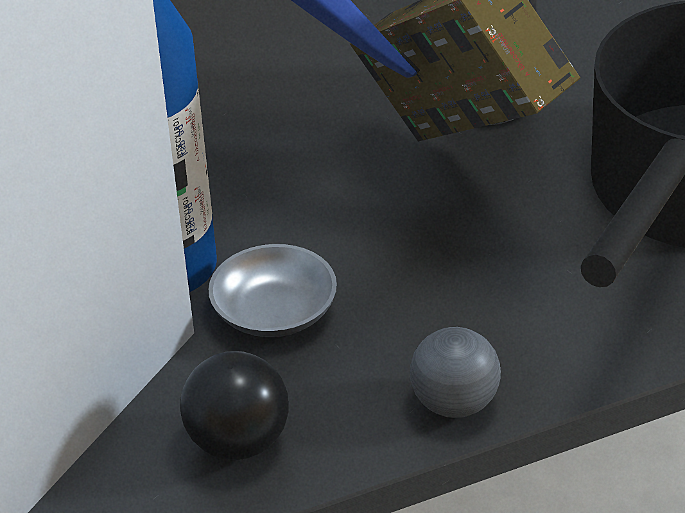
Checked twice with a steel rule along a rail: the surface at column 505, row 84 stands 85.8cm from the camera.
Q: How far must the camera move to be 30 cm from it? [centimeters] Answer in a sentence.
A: It works out to 55.8 cm.
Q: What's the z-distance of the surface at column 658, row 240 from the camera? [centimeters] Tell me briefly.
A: 95.7 cm.
